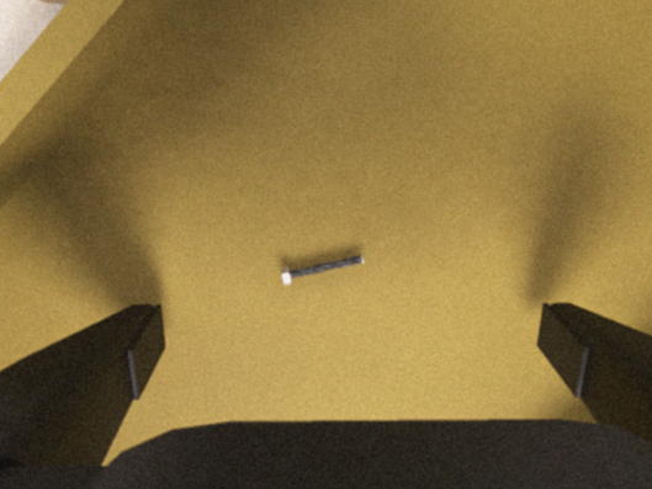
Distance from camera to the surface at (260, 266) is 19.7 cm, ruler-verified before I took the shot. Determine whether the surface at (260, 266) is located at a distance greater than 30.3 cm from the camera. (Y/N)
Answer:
N
